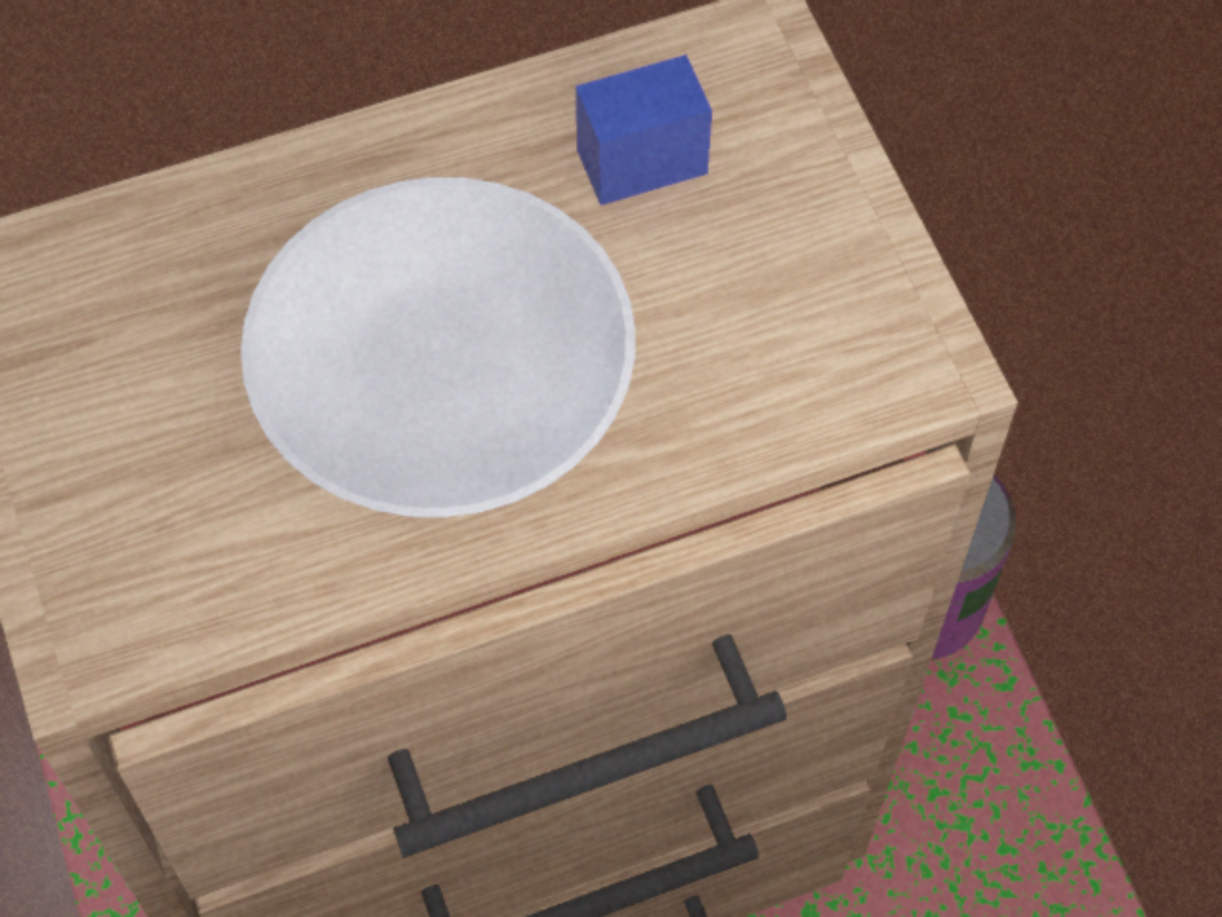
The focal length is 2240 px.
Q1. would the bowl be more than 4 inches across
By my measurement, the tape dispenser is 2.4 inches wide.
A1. Yes

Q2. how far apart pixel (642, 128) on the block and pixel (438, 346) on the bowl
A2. 3.9 inches

